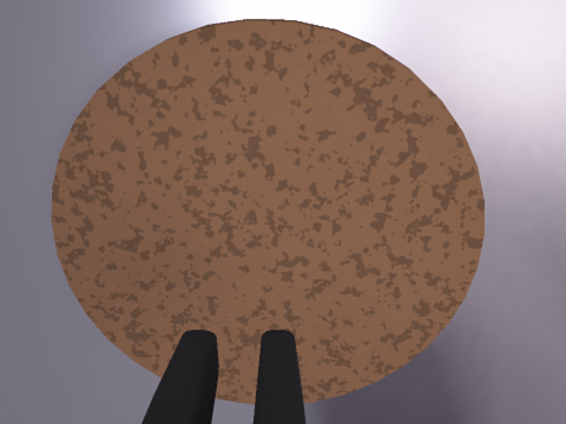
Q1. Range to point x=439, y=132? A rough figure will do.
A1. 0.12m.

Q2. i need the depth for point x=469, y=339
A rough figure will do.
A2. 0.14m.

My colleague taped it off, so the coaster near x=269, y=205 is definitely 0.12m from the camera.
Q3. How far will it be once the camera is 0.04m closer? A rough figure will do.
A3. 0.08m.

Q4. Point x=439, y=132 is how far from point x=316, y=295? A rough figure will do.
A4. 0.05m.

